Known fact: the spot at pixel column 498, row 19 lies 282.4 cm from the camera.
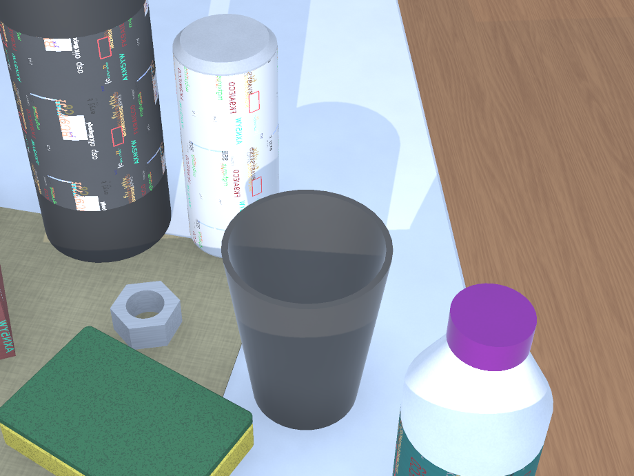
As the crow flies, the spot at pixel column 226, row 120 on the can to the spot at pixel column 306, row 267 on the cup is 10.4 cm.
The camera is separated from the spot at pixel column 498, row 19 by 282.4 cm.
